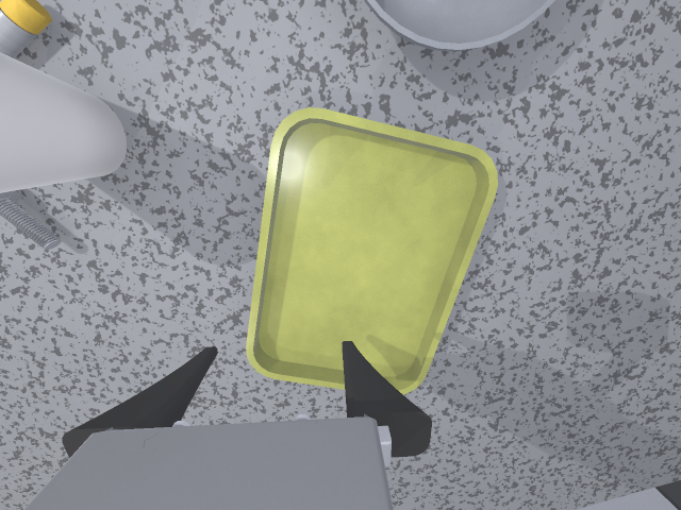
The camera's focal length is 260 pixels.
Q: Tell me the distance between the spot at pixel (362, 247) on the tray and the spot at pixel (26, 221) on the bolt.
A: about 9.8 inches
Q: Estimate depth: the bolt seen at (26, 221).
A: about 7.4 inches
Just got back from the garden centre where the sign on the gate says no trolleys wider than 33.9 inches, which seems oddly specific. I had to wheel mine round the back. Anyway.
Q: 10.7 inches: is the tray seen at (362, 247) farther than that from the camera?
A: no
